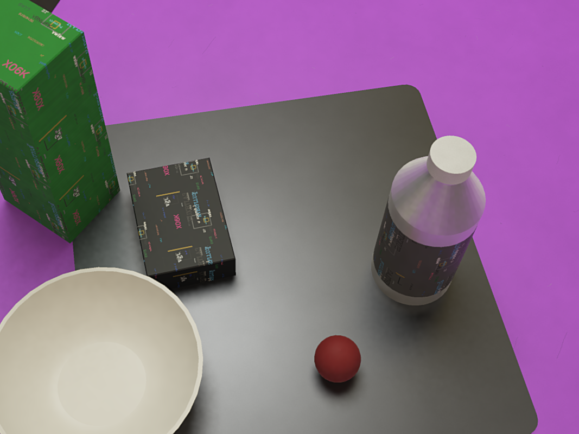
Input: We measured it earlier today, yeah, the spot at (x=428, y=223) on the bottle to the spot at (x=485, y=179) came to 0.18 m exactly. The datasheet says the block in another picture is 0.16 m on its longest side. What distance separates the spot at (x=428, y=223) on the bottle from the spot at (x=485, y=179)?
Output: 0.18 m.
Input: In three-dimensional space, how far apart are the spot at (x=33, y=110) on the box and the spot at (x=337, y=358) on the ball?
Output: 0.265 m.
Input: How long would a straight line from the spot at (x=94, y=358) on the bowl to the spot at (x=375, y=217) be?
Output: 0.25 m.
